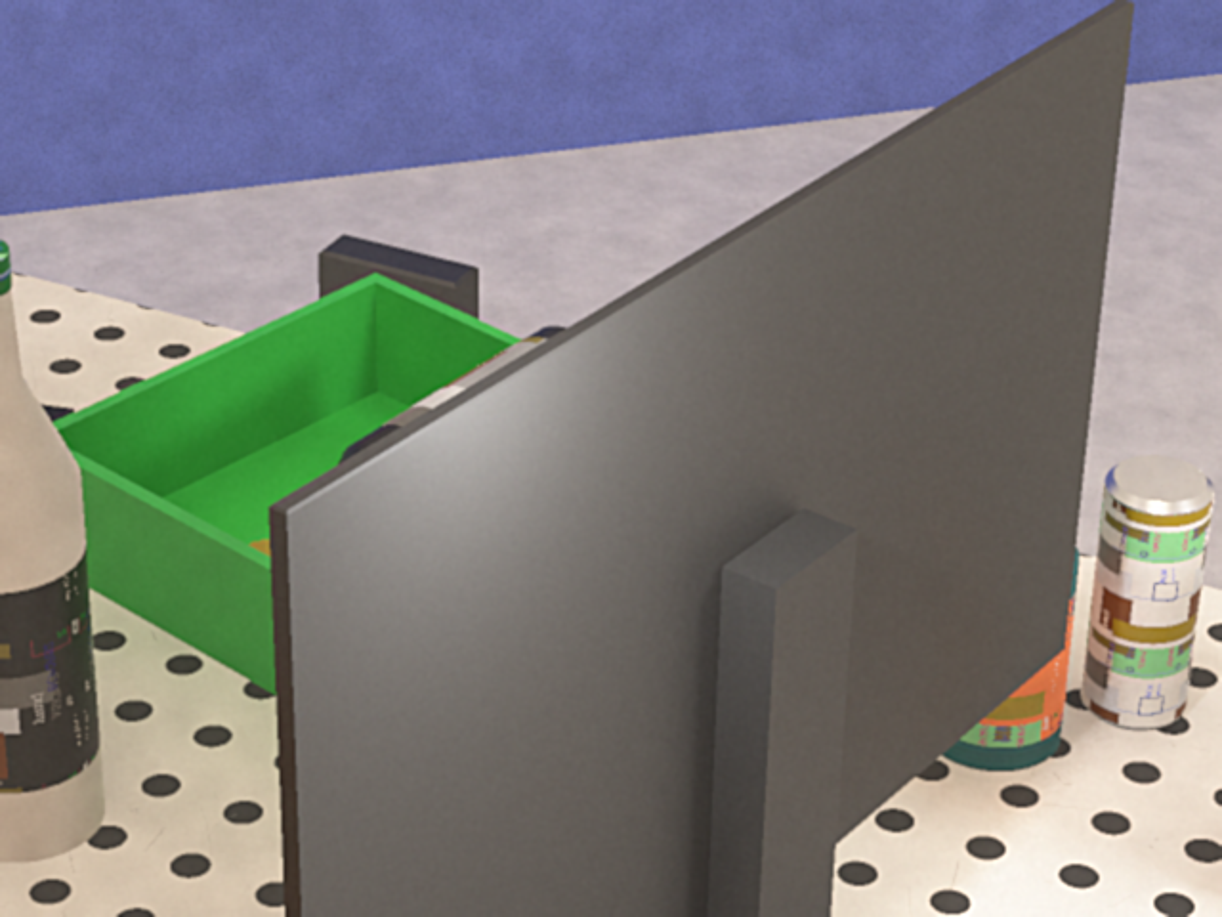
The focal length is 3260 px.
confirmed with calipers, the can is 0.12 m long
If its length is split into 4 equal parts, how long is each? 0.03 m
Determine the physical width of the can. 0.04 m
